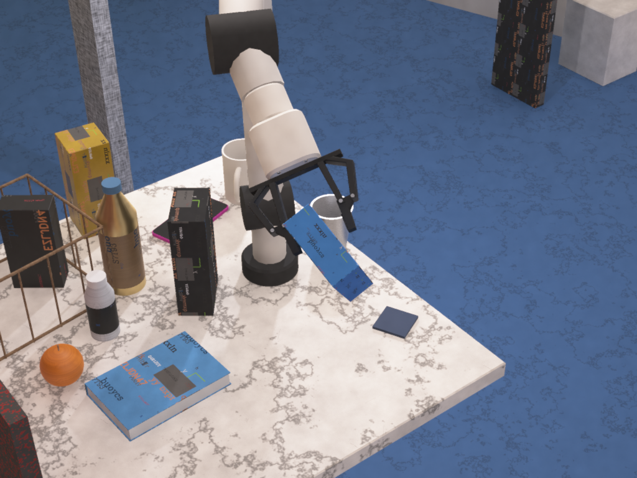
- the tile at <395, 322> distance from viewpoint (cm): 171
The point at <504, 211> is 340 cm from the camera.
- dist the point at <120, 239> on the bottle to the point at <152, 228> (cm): 22
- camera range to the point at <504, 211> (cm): 340
